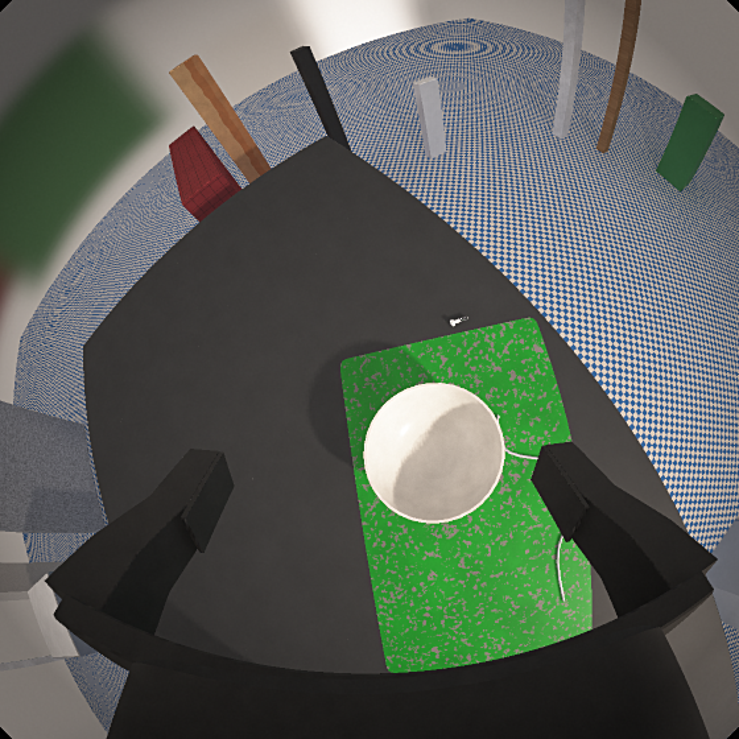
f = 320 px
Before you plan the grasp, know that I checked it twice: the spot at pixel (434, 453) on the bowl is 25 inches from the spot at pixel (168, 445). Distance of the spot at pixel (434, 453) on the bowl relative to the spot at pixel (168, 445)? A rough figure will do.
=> According to the information above, 25 inches.
